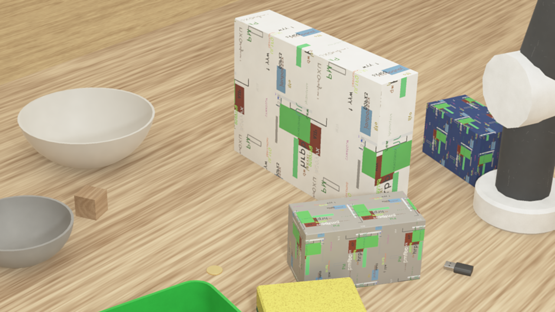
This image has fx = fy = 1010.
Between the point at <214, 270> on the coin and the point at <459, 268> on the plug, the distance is 27.8 centimeters.
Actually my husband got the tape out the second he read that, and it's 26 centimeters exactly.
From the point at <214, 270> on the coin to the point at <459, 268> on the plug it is 26 centimeters.
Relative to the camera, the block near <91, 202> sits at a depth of 115.5 centimeters.
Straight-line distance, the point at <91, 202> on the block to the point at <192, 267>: 15.6 centimeters.
